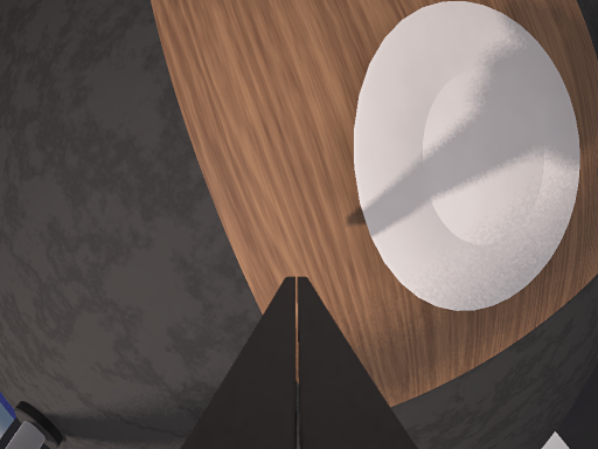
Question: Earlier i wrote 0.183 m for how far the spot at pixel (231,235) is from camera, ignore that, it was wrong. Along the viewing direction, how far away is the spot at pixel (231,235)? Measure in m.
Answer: roughly 0.152 m

